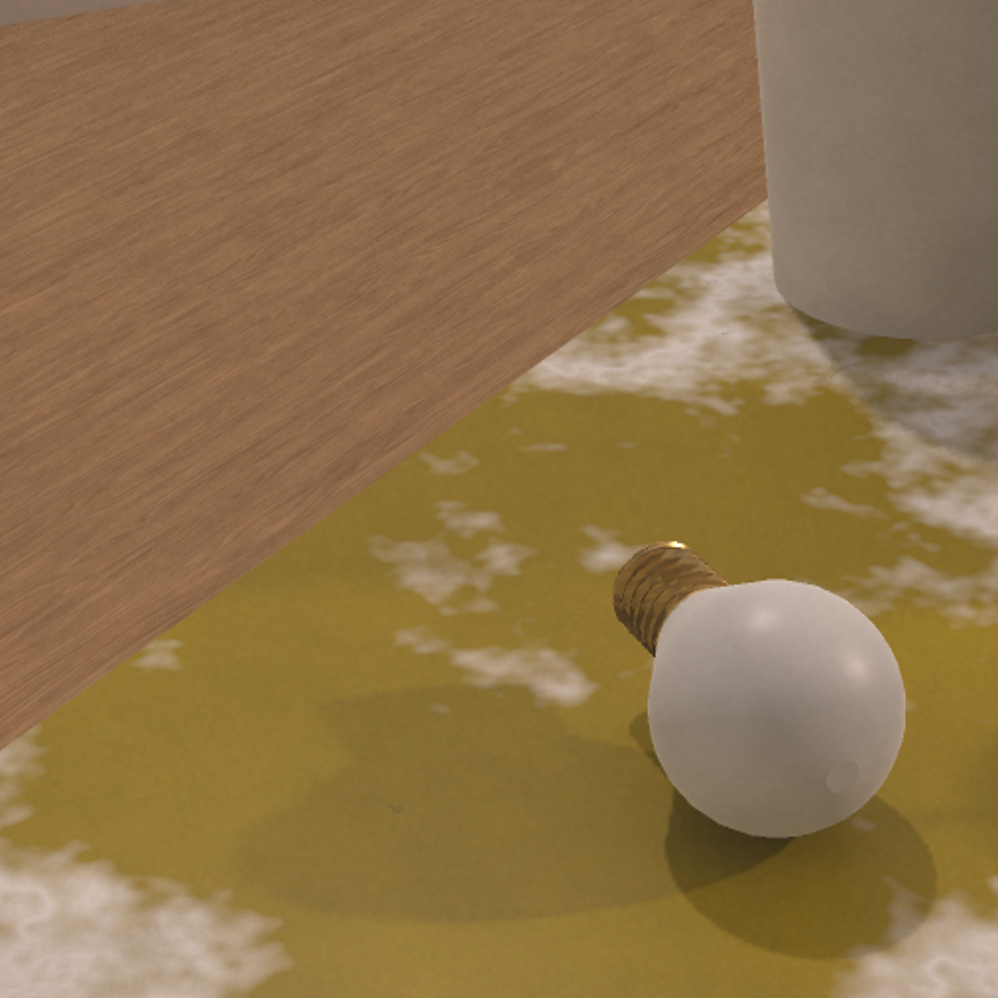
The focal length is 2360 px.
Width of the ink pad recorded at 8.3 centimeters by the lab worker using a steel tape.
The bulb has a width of 3.7 centimeters.
